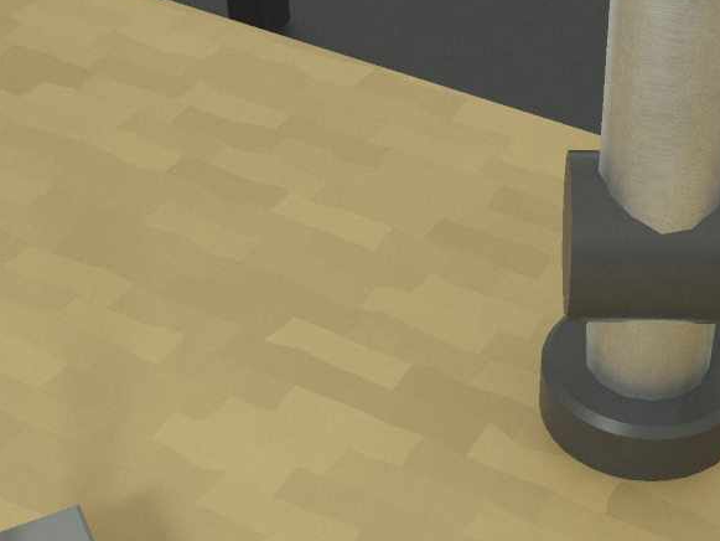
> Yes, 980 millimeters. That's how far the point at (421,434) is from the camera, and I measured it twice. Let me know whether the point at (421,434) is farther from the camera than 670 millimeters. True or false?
True.
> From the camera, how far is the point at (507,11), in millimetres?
3212
